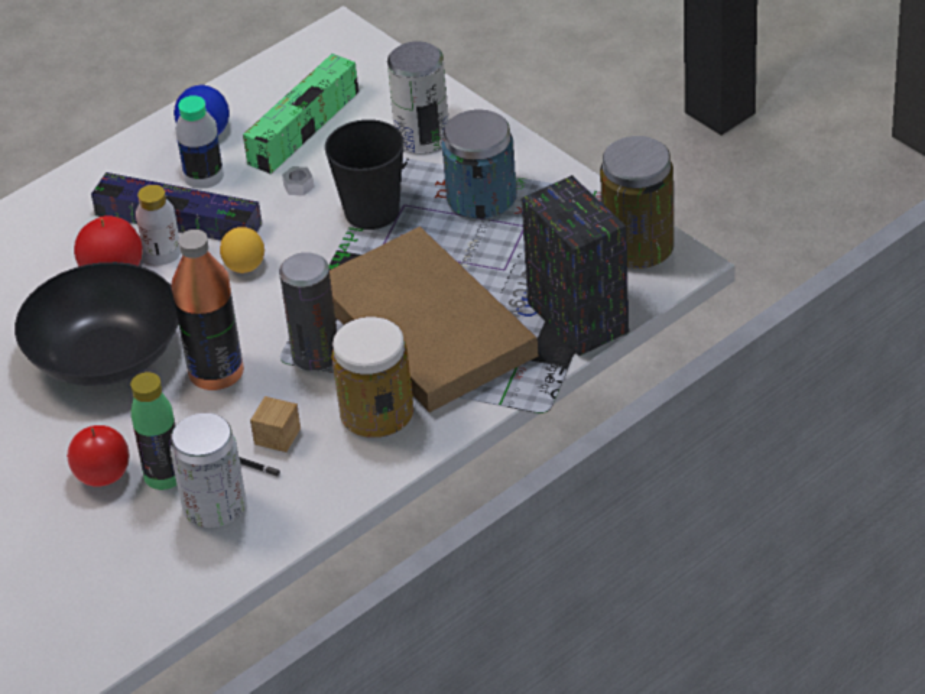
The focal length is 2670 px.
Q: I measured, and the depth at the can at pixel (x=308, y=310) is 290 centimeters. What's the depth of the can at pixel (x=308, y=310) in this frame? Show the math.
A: Depth ≈ 290.0 cm (your figure)
Answer: 290.0 cm
